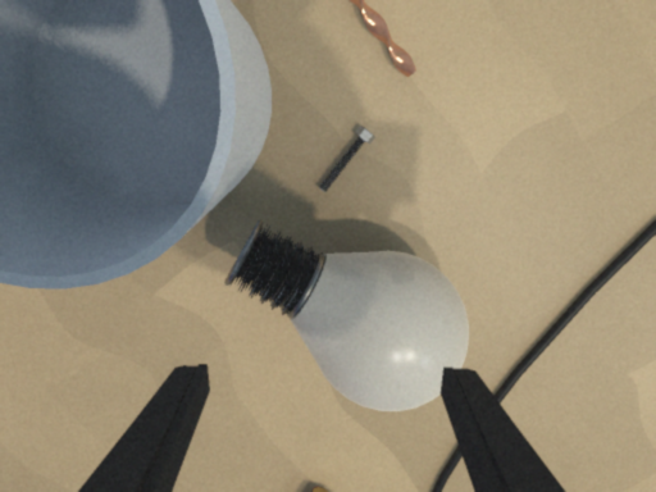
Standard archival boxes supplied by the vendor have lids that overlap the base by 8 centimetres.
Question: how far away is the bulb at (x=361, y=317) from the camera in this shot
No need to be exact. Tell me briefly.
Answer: Looks like 14 centimetres.

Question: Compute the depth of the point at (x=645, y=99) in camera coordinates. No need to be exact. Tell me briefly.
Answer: Depth: 17 centimetres.

